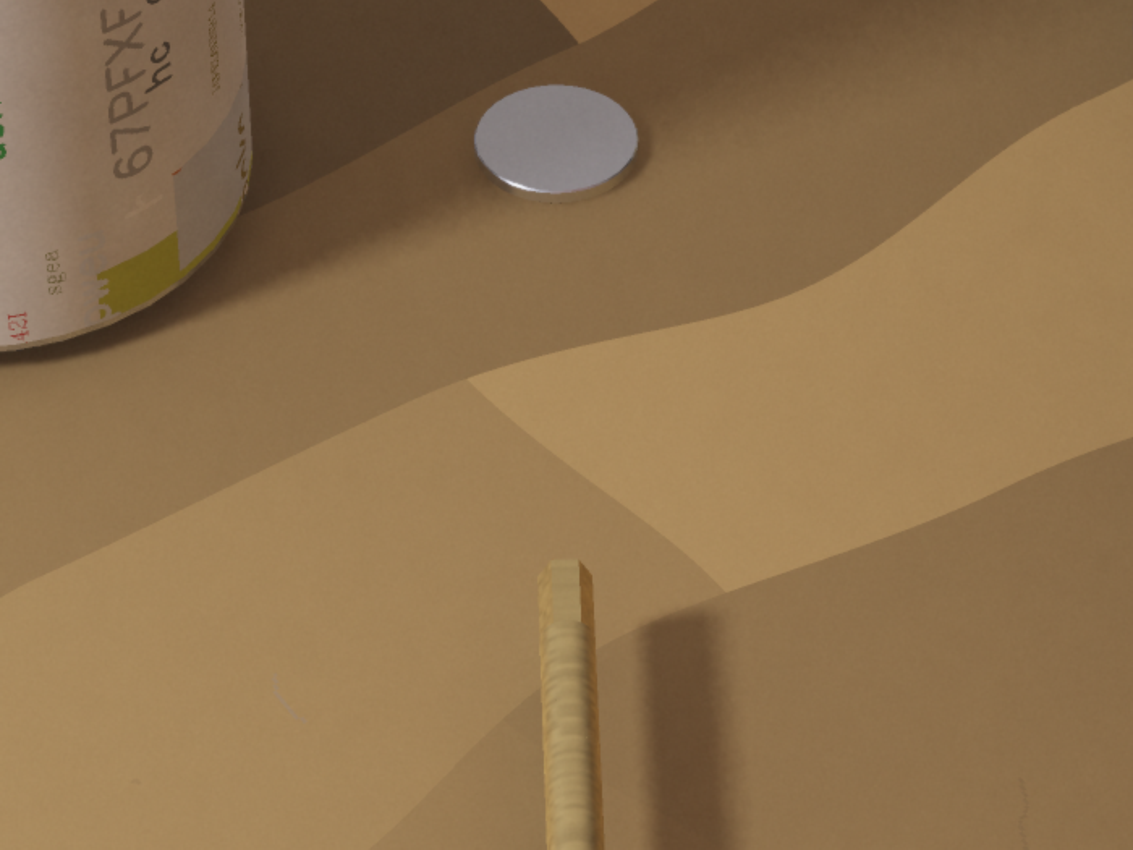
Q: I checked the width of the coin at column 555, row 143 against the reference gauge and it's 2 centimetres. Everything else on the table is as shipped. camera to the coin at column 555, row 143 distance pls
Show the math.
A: Actual size ~ 2.0 cm (your figure)
Edges: (475, 144), (636, 144)
Size in the image = 636 - 475 = 161 px
Focal length ~ 5100 px
Depth = focal length * actual size / size in the image = 5100 * 2.0 / 161 = 63.4 cm
